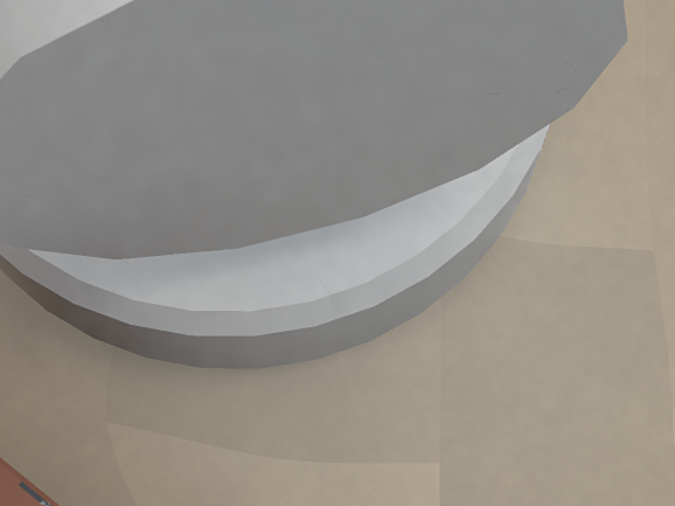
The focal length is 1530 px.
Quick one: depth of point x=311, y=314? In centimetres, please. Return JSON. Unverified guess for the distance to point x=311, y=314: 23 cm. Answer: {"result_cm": 30}
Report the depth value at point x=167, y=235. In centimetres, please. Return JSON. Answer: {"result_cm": 27}
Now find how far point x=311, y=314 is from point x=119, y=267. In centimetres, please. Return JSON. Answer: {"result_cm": 4}
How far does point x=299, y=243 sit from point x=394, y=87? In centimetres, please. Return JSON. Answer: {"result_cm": 8}
